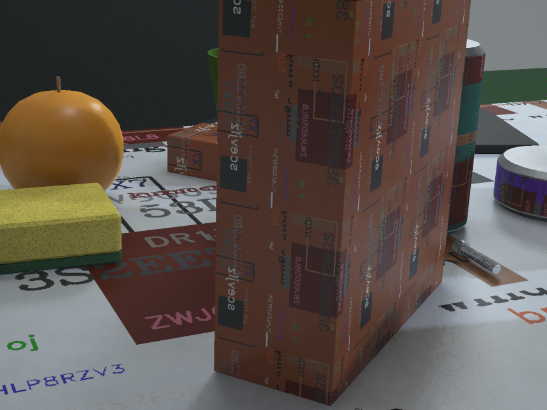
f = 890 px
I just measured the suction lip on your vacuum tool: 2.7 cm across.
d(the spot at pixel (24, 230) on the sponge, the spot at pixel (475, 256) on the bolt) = 26 cm.
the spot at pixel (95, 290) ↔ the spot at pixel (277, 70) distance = 20 cm.
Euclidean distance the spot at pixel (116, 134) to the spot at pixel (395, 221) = 25 cm.
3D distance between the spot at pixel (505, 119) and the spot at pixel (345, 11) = 62 cm.
